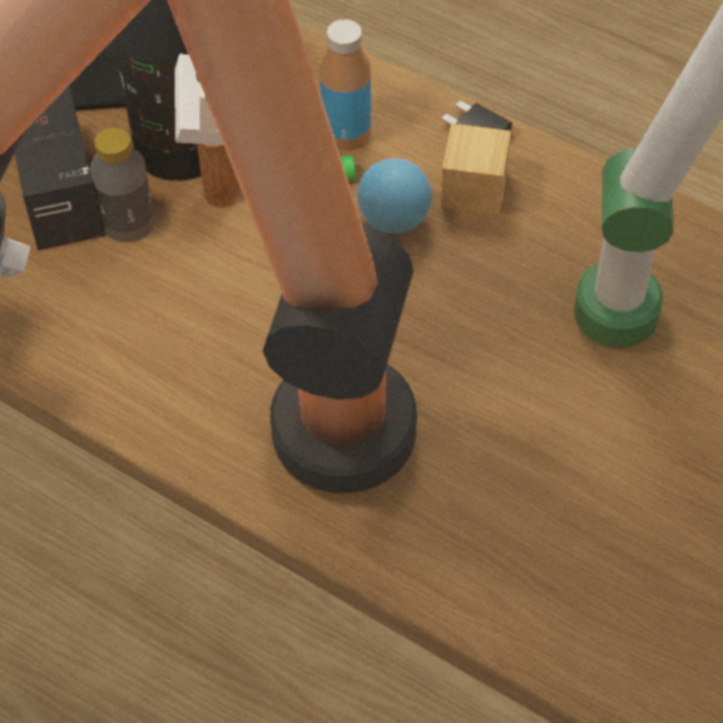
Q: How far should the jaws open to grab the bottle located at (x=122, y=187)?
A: Maybe 5 cm.
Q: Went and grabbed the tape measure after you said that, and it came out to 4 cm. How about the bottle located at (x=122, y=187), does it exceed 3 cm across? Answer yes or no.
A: Yes.
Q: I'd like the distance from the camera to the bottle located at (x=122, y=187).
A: That's 122 cm.
